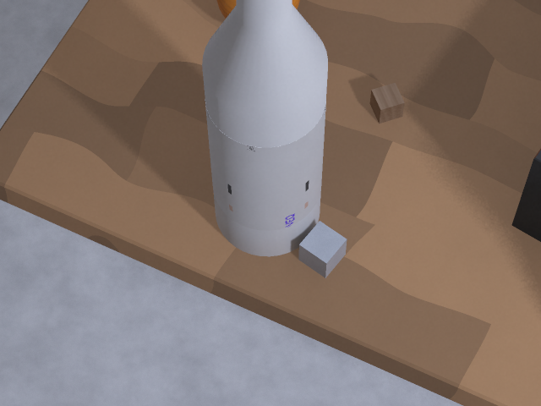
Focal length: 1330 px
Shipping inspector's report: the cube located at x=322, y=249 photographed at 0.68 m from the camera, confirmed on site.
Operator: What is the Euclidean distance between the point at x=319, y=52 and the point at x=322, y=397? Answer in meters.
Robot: 0.794 m
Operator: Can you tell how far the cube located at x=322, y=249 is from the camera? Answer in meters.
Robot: 0.68 m
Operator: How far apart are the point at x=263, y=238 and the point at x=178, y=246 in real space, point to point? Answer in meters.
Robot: 0.05 m
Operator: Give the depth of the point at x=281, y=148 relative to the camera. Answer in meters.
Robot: 0.603 m
